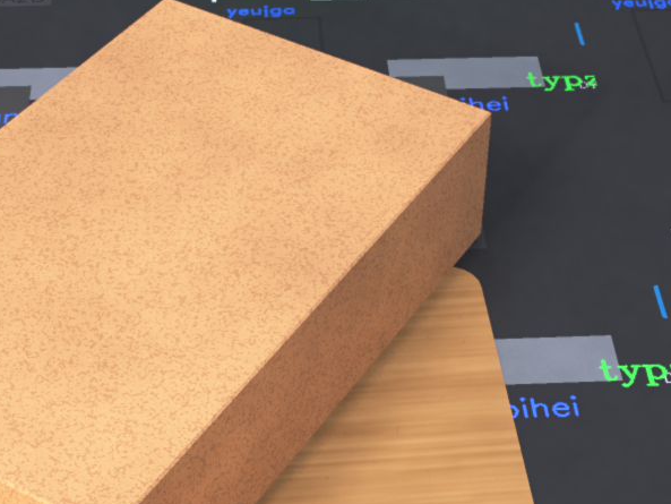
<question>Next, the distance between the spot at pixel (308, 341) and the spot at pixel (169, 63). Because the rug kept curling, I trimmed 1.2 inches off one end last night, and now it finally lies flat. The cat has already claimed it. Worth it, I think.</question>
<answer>roughly 5.8 inches</answer>
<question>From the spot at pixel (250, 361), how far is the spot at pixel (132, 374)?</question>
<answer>roughly 1.4 inches</answer>
